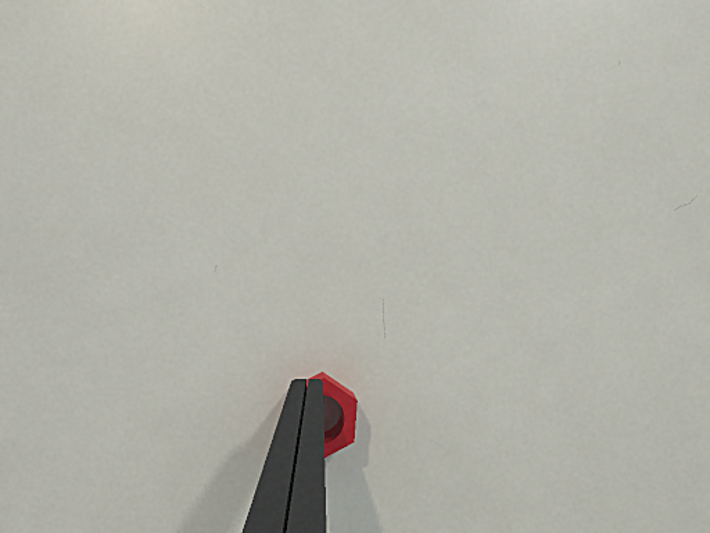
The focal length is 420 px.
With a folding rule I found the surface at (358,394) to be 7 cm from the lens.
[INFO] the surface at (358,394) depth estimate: 7 cm
